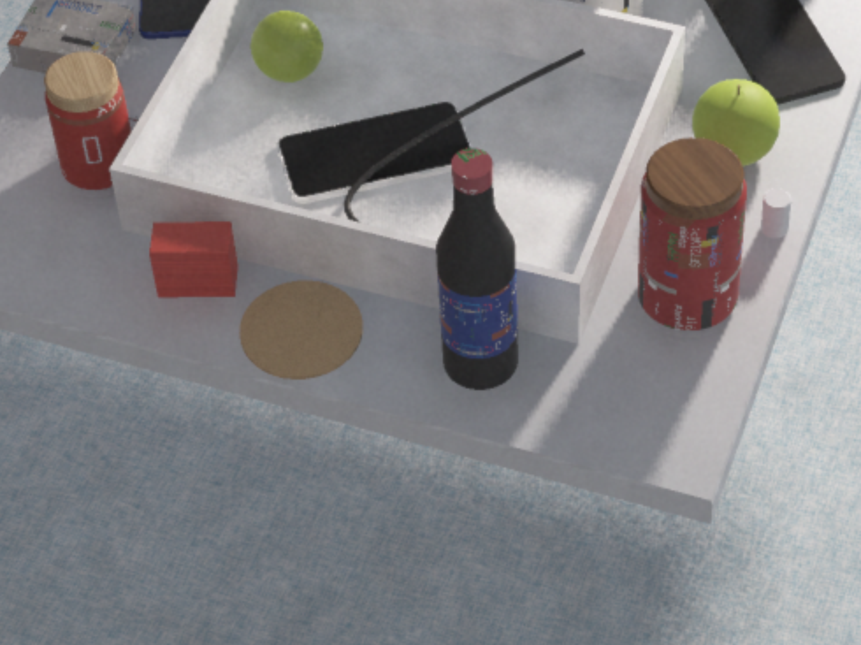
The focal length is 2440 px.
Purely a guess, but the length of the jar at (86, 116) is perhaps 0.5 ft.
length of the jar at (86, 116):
0.4 ft.
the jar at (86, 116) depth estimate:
6.5 ft.
